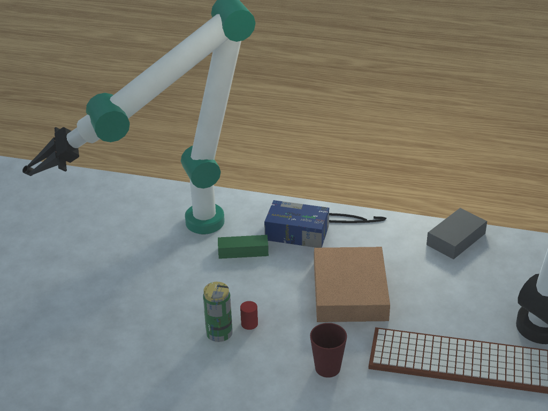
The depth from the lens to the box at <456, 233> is 8.3 feet.
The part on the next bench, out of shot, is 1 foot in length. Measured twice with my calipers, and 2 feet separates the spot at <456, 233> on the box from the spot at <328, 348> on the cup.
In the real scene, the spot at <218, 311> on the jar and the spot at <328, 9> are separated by 10.7 feet, point to point.
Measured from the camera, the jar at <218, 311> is 7.4 feet away.
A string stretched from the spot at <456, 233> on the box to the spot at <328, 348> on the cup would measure 2 feet.
